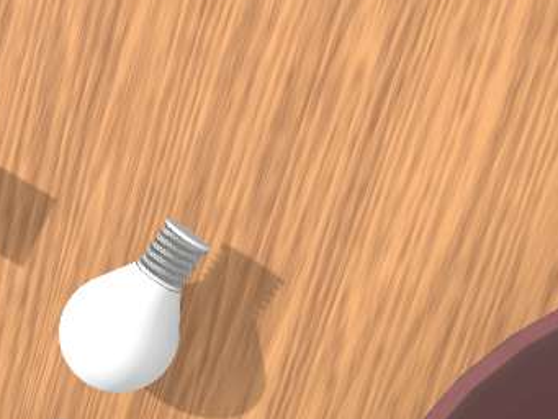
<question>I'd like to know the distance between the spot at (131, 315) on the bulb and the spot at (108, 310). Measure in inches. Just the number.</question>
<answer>0.2</answer>
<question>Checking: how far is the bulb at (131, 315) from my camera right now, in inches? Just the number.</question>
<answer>6.3</answer>
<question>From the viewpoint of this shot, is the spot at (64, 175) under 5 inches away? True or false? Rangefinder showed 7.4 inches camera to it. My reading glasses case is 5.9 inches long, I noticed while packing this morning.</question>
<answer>False.</answer>
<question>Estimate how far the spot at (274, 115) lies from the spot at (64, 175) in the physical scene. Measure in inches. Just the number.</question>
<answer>2.4</answer>
